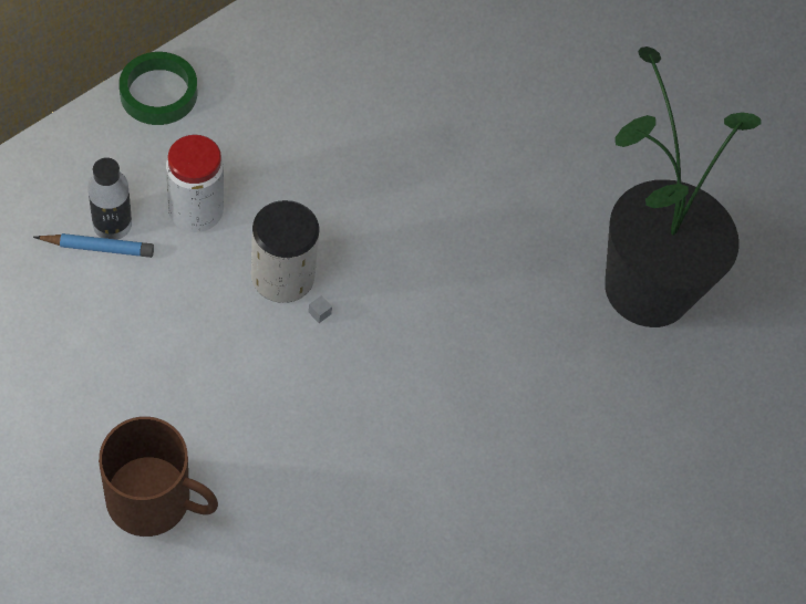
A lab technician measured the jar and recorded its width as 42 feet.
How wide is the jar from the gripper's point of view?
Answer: Roughly 0.2 feet. The 42 feet figure must have the wrong number or unit.
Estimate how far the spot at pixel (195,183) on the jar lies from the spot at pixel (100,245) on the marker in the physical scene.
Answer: about 0.5 feet
